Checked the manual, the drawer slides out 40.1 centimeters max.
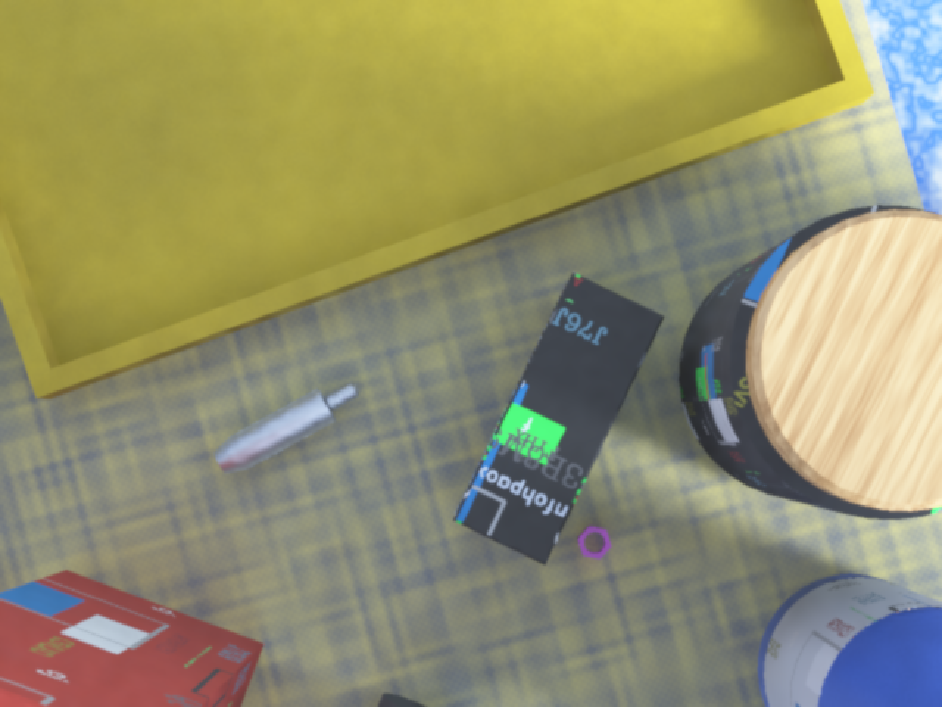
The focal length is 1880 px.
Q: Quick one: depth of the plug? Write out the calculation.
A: Real span ≈ 5.0 cm
Edges: (218, 463), (356, 388)
Span in pixels = sqrt((356 - 218)^2 + (463 - 388)^2) = 157 px
Depth = focal length * real span / span in pixels = 1880 * 5.0 / 157 = 59.9 cm
